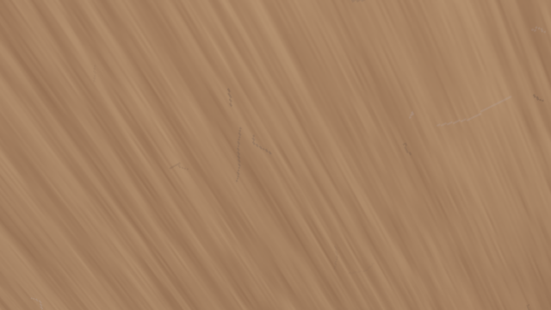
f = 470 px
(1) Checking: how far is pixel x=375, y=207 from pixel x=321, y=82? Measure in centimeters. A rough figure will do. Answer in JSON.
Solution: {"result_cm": 3}
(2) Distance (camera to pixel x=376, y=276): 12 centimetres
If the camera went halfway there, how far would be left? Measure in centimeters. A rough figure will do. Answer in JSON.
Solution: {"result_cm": 6}
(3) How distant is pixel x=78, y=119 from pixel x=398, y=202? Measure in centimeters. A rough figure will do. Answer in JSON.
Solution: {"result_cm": 8}
